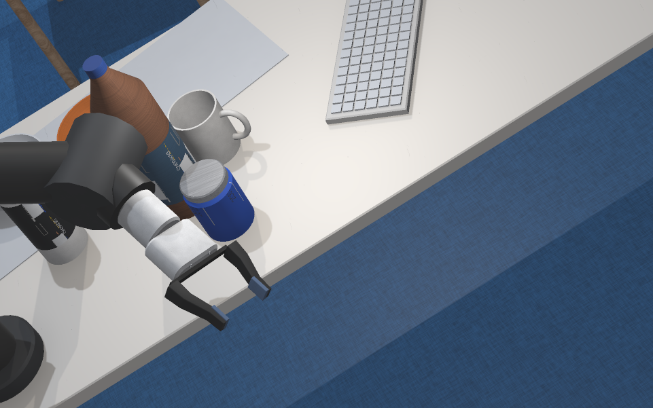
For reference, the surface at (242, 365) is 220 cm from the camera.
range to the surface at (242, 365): 220 cm
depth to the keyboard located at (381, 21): 180 cm
